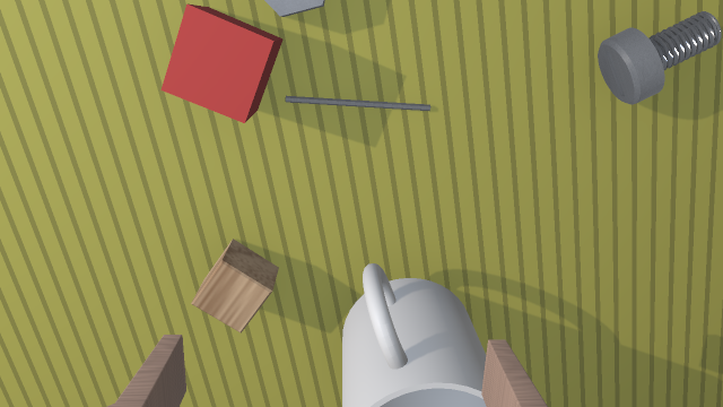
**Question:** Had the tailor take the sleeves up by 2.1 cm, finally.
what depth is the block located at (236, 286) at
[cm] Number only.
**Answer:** 30.1

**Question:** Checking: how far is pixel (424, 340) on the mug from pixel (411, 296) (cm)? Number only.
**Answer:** 4.7

